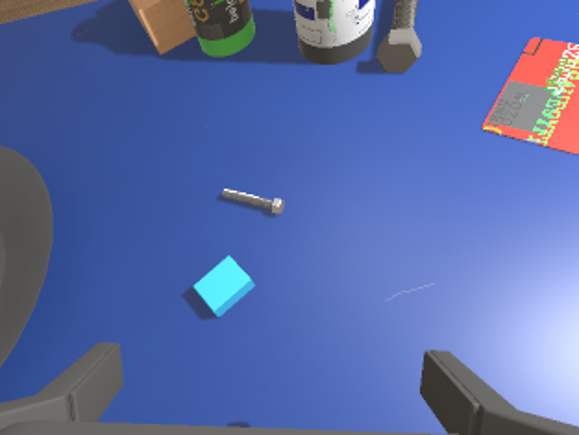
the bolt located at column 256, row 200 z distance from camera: 9.7 inches
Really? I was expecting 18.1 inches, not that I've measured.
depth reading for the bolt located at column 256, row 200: 9.7 inches
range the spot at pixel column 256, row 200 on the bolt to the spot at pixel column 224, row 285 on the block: 2.5 inches
